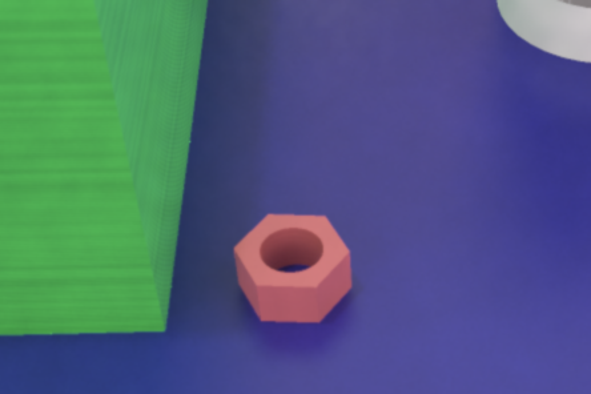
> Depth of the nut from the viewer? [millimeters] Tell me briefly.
About 262mm from the camera.
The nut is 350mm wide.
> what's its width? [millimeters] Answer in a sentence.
That 350mm doesn't fit this picture. I'd estimate 21mm.
